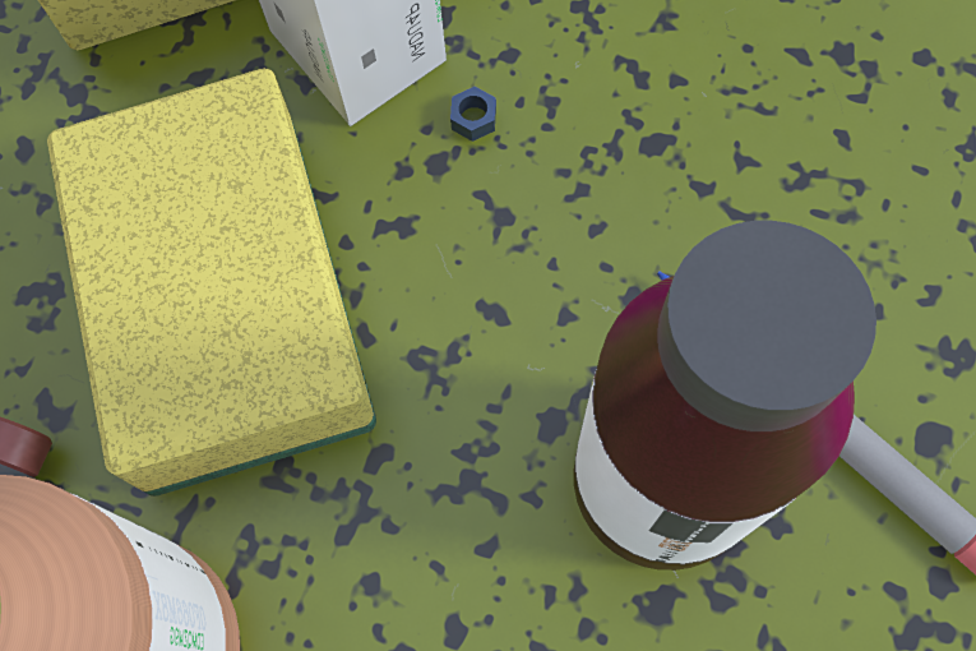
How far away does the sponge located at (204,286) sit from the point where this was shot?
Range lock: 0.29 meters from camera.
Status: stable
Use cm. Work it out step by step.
Distance from the camera ~ 29.0 cm (your figure)
There's nothing to calculate: the depth is 29.0 cm.
